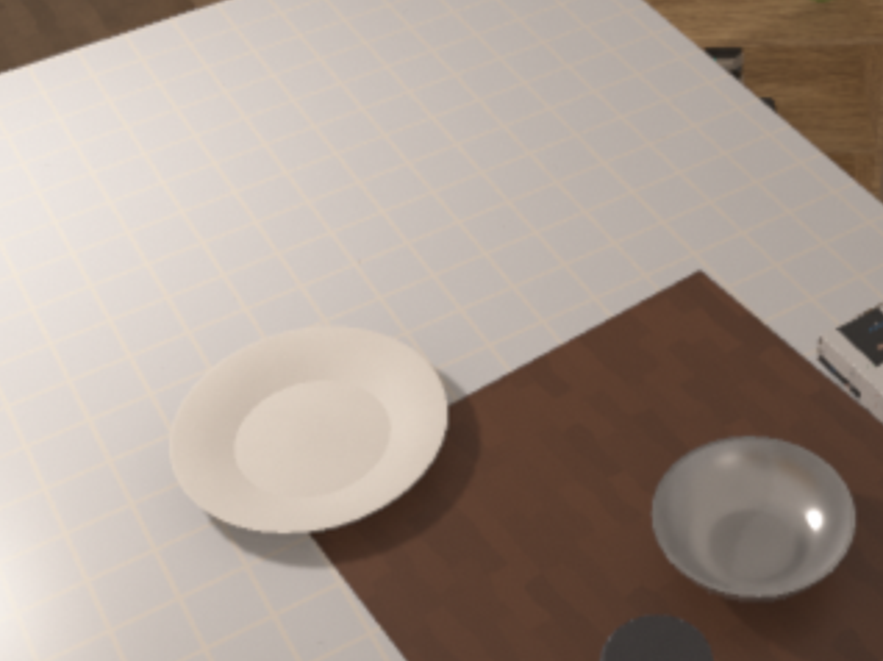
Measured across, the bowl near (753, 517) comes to 130 mm.
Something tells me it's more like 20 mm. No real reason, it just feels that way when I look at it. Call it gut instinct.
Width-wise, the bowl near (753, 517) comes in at 130 mm.
